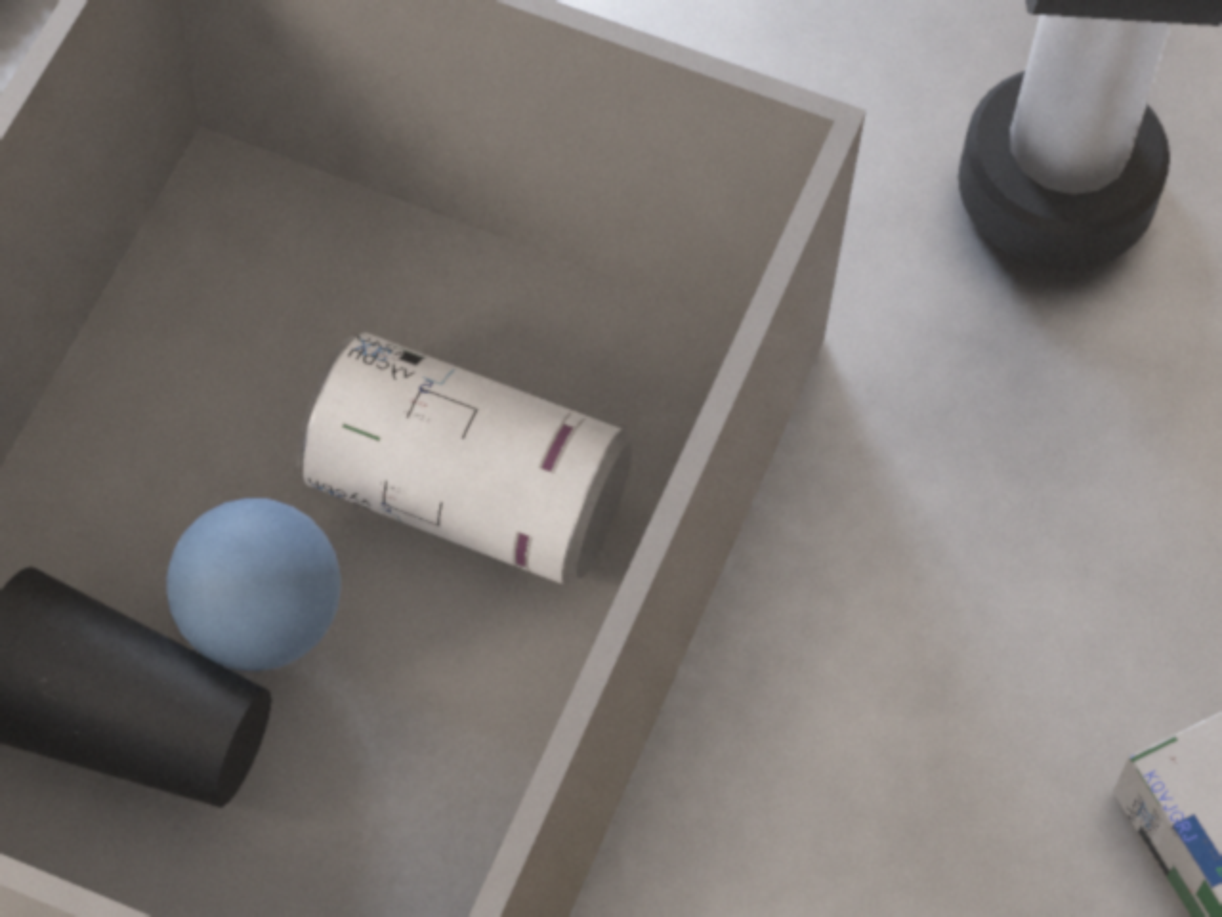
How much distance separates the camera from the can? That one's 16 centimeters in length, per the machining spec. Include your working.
Physical size ≈ 16.0 cm (as stated)
Edge pixels: (310, 399), (613, 514)
Size in the image = √((613 − 310)² + (514 − 399)²) = 324 px
Focal length ≈ 2990 px
Depth = focal length × physical size / size in the image = 2990 × 16.0 / 324 = 147.7 cm
